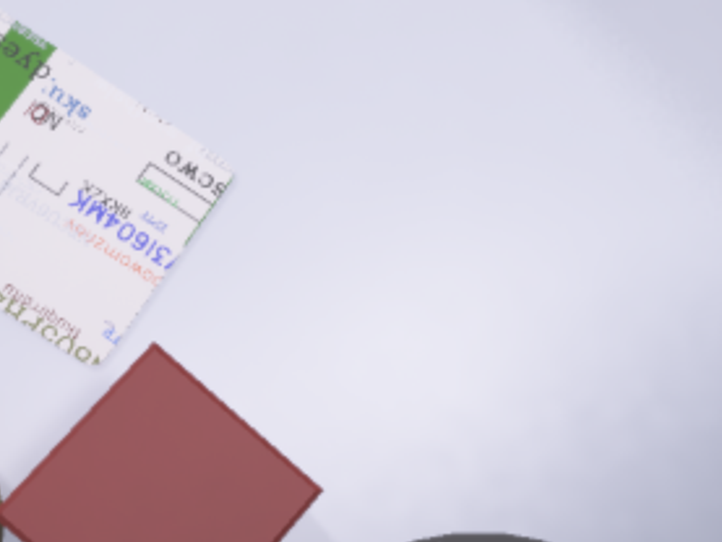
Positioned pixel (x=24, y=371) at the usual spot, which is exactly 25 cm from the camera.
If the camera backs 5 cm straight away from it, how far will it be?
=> It works out to 30 cm.
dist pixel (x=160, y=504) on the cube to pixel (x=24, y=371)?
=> Straight line: 5.7 cm.
